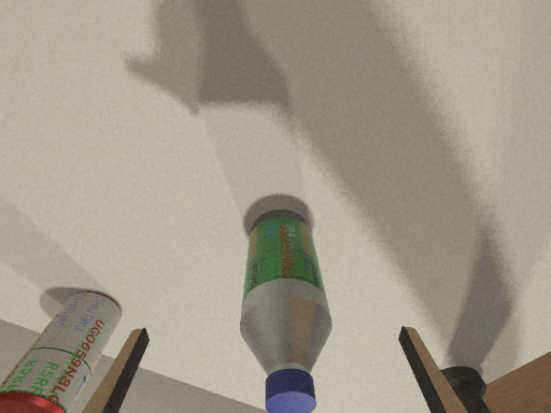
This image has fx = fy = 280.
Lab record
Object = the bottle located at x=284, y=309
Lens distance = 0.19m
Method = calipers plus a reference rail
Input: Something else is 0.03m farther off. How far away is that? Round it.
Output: 0.22m
